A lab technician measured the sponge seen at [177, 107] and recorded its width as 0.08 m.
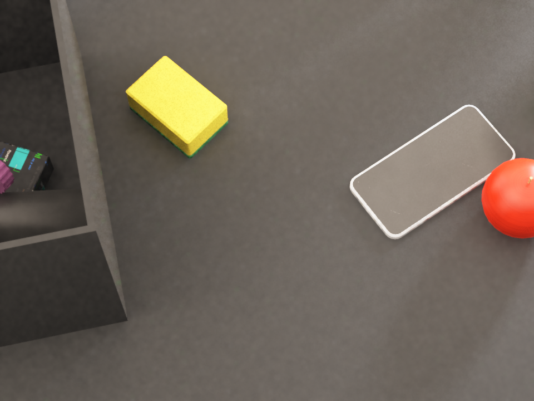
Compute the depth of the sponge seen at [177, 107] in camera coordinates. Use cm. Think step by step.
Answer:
Actual span ≈ 8.0 cm (given)
Edge pixels: (156, 131), (197, 82)
Span in pixels = √((197 − 156)² + (131 − 82)²) = 64 px
Focal length ≈ 1210 px
Depth = focal length × actual span ÷ span in pixels = 1210 × 8.0 ÷ 64 = 151.2 cm
